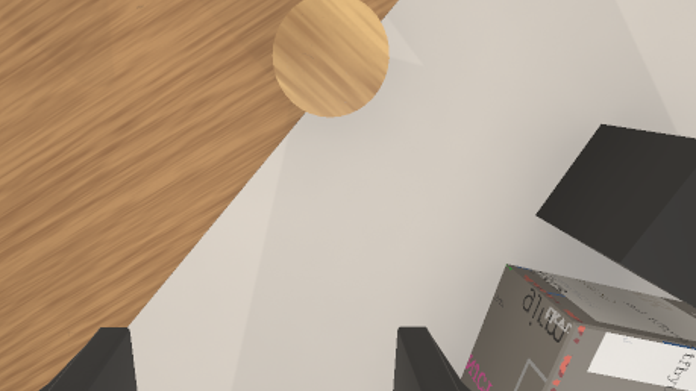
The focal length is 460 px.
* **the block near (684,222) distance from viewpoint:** 130 mm
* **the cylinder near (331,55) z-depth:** 129 mm
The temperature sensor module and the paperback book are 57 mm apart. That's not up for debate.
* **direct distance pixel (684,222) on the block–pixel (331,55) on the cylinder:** 105 mm
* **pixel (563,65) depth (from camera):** 162 mm
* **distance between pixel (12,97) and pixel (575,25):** 183 mm
